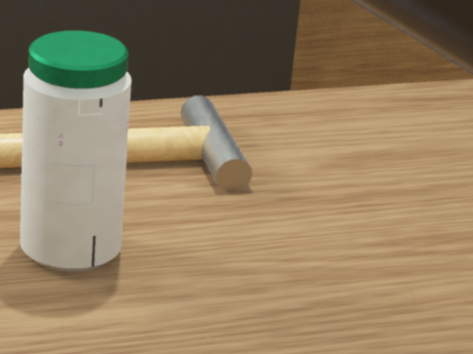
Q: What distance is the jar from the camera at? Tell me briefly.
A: 0.94 m.
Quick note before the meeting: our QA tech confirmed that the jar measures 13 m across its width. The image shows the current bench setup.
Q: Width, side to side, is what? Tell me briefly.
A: Roughly 0.065 m. The 13 m figure must have the wrong number or unit.
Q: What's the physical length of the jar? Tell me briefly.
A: Maybe 0.152 m.
